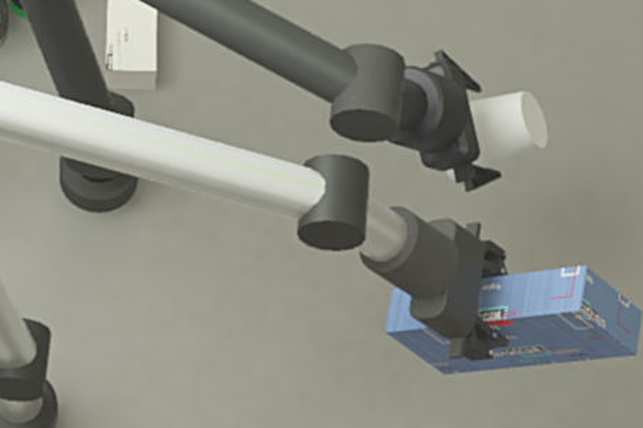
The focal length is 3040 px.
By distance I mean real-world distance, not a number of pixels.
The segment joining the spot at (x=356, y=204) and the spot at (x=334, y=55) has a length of 0.7 feet.
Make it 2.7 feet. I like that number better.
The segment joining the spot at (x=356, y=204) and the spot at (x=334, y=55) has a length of 0.7 feet.
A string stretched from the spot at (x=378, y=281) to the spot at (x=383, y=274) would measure 1.6 feet.
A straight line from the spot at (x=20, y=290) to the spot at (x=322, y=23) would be 1.3 feet long.
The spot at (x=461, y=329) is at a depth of 7.9 feet.
